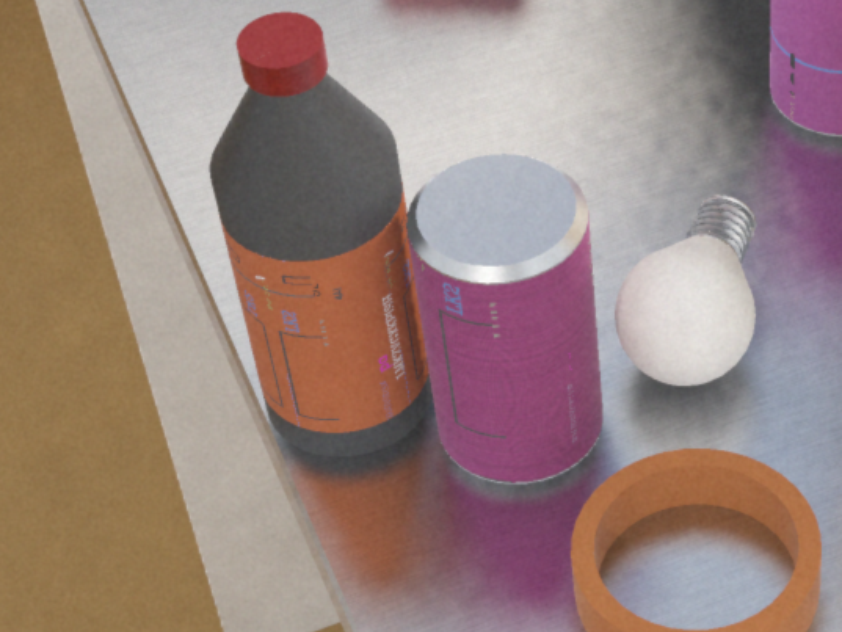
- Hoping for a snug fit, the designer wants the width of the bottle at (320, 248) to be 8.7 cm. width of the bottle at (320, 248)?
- 6.5 cm
